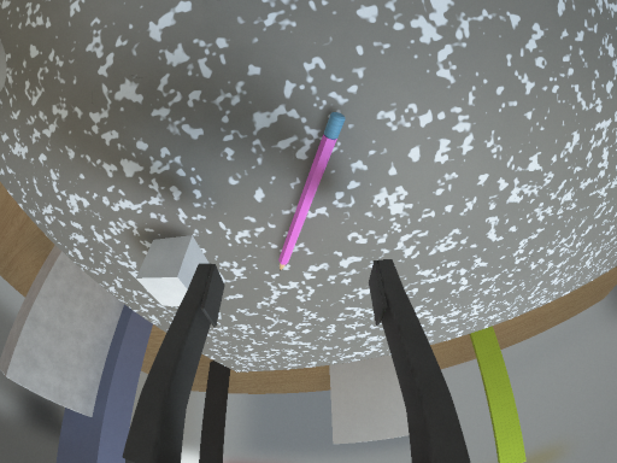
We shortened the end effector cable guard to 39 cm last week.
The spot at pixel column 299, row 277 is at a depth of 24 cm.
